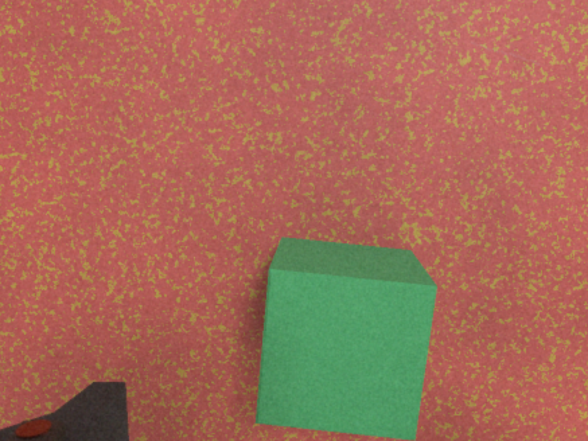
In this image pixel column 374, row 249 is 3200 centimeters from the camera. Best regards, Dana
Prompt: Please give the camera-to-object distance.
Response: 3200 centimeters can't be right. It looks like about 17.2 centimeters.

